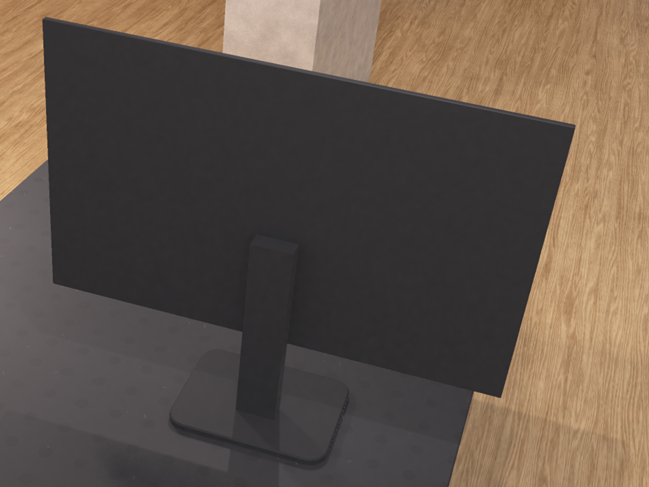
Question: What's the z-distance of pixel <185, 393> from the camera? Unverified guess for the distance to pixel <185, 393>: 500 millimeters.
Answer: 1408 millimeters

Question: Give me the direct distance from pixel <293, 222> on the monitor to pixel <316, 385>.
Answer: 308 millimeters

